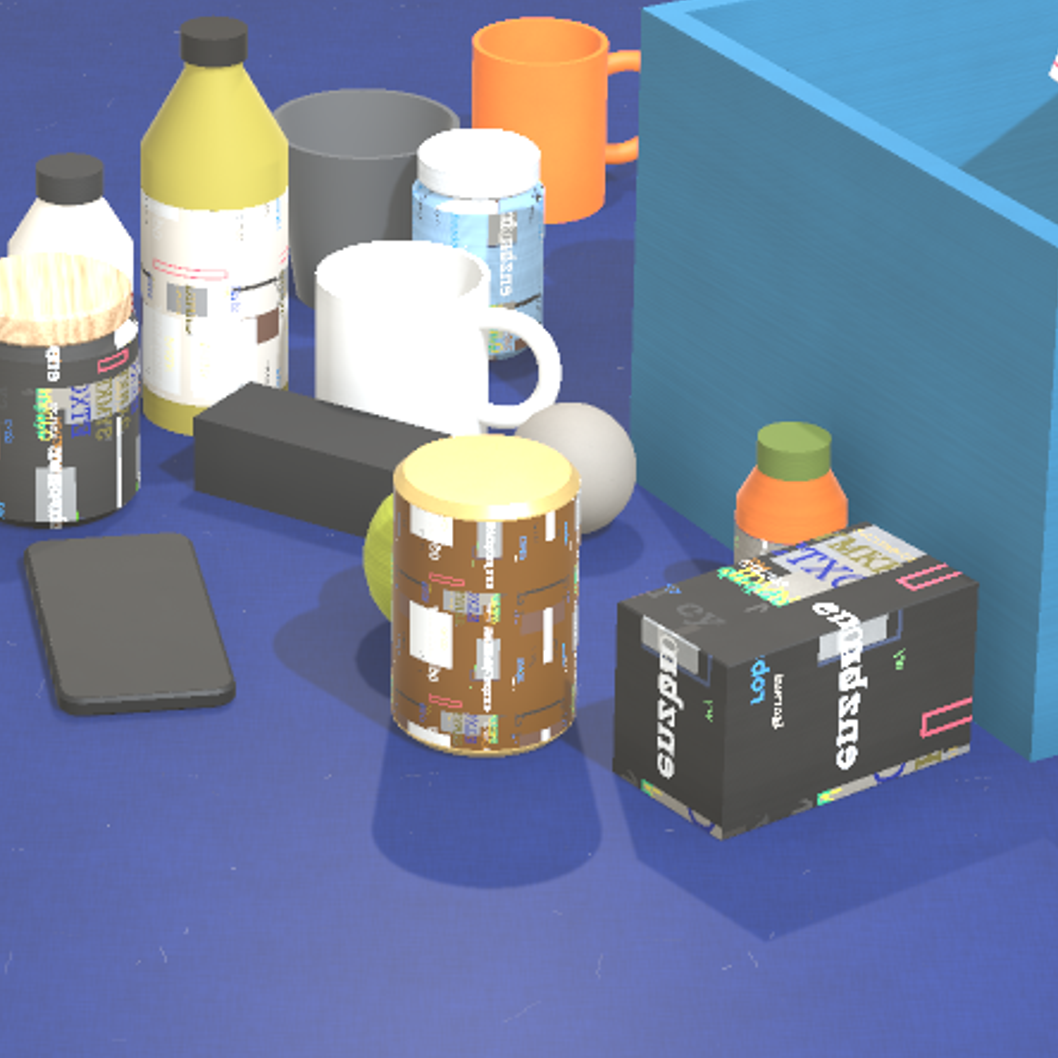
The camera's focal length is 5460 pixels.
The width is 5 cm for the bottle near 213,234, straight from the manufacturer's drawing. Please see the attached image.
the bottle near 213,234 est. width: 5 cm
